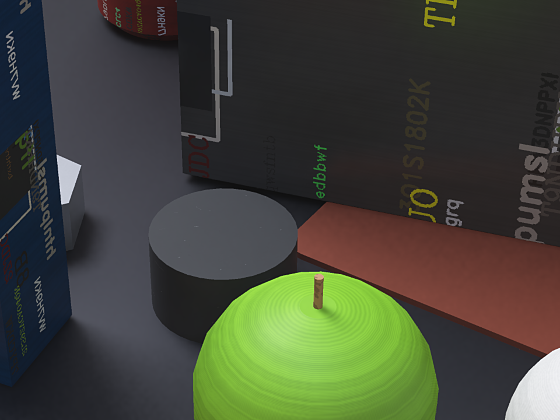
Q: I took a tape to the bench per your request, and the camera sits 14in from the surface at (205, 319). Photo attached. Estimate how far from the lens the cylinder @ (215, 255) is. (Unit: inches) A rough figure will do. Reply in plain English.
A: 14in.
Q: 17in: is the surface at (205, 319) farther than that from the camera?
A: No
